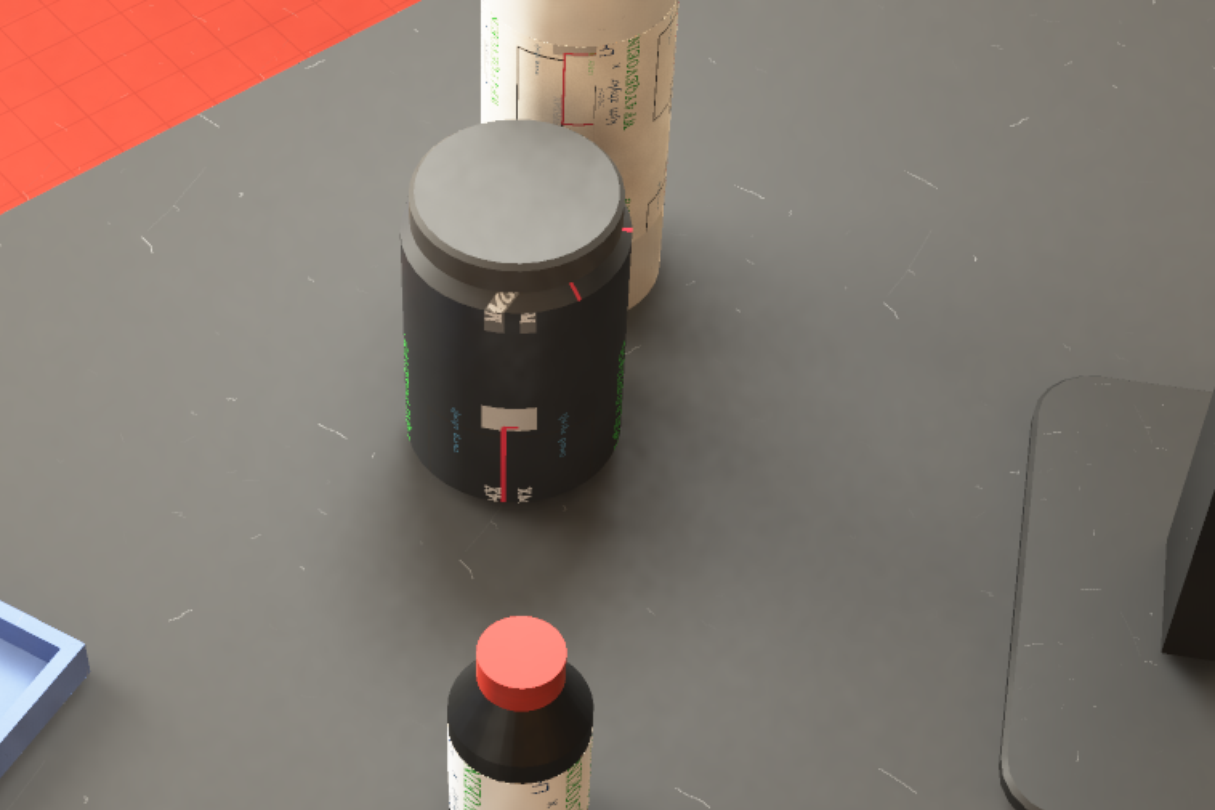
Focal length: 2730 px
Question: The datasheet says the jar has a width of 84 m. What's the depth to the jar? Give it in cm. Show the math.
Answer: 84 m can't be right, so I'll go by the picture.
Physical size: about 8.4 cm
Edge pixels: (403, 310), (627, 310)
Size in the image = 627 - 403 = 224 px
Depth = focal length * physical size / size in the image = 2730 * 8.4 / 224 = 102.4 cm
